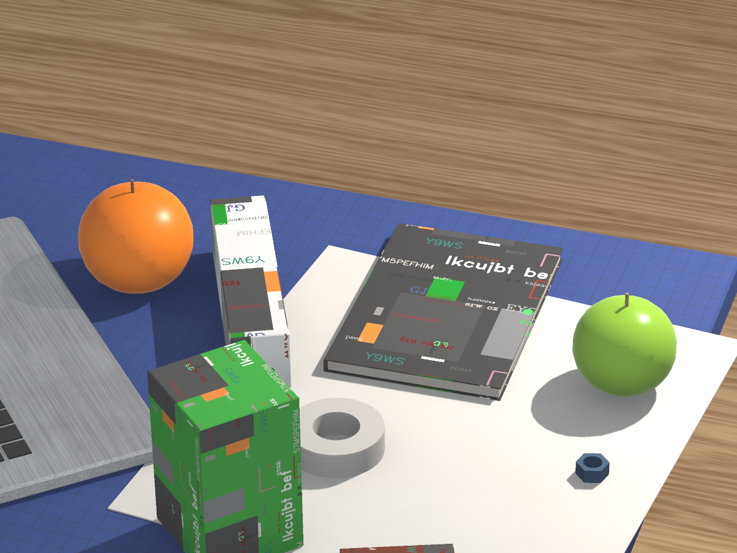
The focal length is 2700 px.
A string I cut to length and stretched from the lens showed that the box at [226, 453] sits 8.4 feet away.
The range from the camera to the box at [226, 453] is 8.4 feet.
